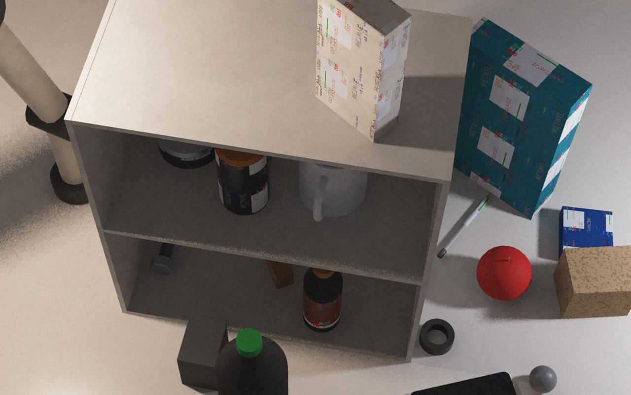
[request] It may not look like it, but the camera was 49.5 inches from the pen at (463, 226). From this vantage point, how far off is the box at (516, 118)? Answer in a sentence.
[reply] The camera is 45.7 inches from the box at (516, 118).
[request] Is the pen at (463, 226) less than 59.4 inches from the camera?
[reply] yes
